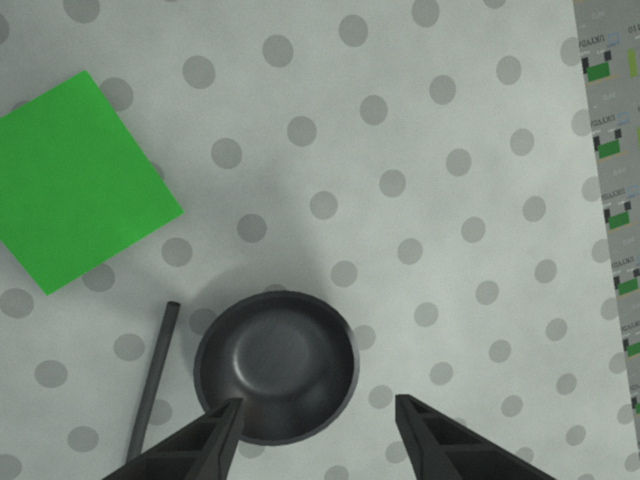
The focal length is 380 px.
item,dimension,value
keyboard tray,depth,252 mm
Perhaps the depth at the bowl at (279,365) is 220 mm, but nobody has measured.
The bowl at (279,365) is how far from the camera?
199 mm.
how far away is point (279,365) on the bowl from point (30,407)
122 mm.
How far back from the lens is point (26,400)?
185 mm.
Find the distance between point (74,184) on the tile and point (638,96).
1227 mm.
